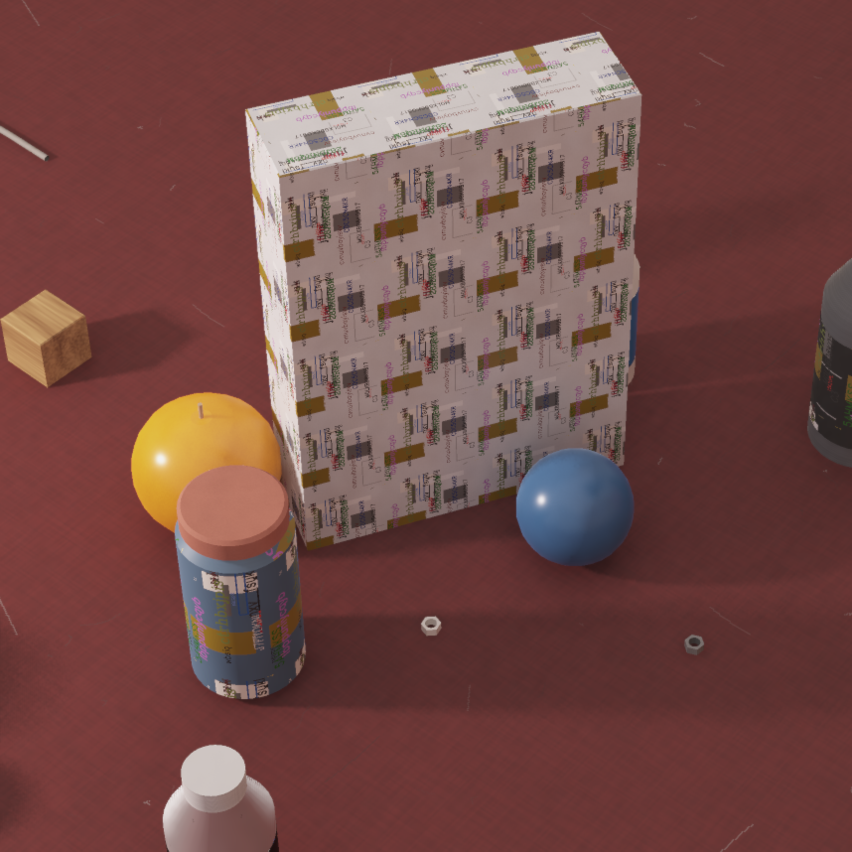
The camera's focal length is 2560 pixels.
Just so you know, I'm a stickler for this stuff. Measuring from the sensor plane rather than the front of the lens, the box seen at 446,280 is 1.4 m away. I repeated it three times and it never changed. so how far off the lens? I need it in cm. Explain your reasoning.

Depth = 140.0 cm (as stated)
No estimate is needed, so the answer is 140.0 cm.
